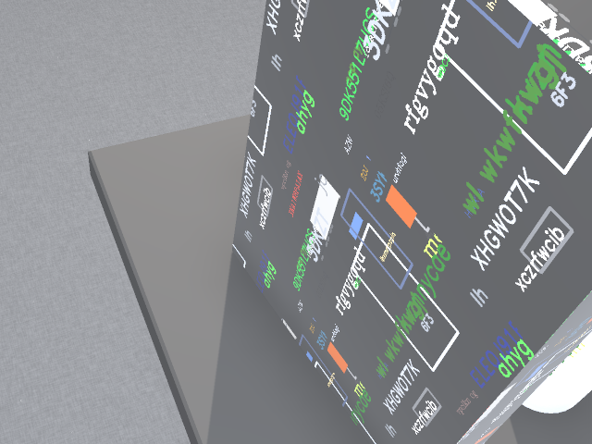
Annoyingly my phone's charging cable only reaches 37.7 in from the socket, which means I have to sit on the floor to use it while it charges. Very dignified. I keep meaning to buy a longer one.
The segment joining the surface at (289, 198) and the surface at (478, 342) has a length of 5.4 in.
